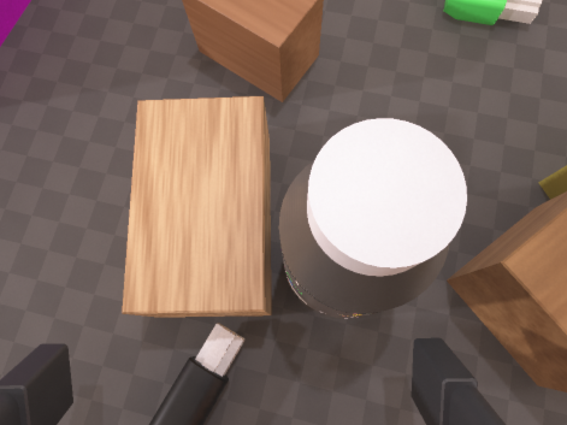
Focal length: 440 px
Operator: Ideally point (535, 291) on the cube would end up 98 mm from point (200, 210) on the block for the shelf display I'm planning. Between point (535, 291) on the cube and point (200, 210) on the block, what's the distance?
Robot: approx. 102 mm
